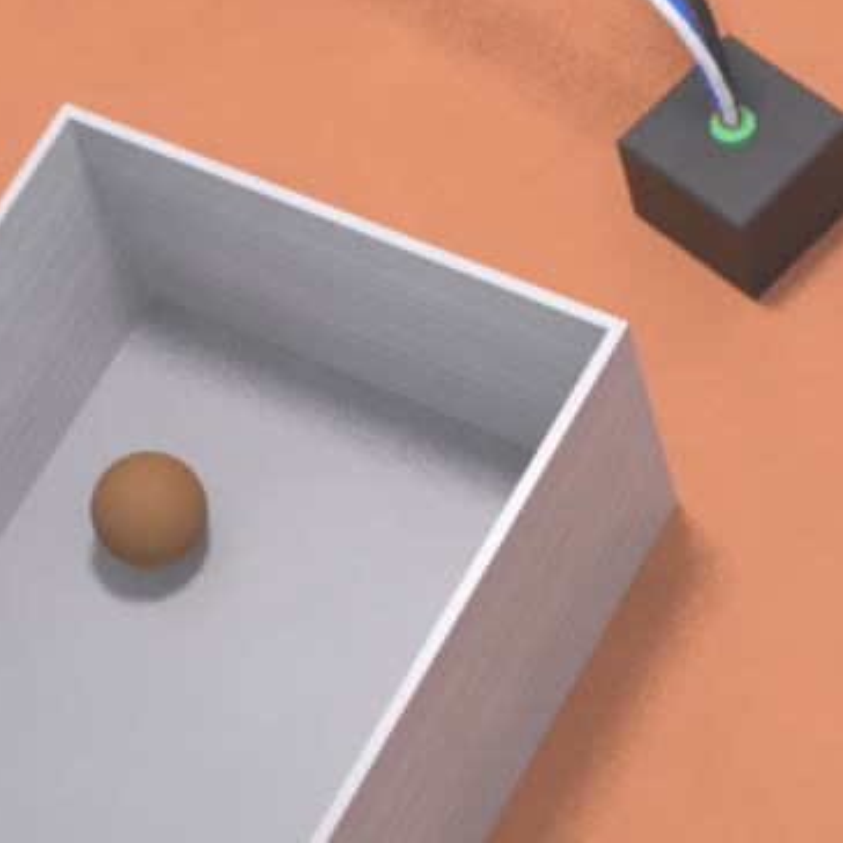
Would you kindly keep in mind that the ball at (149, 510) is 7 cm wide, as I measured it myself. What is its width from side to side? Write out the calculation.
Real size = 7.0 cm (as stated)
Answer: 7.0 cm
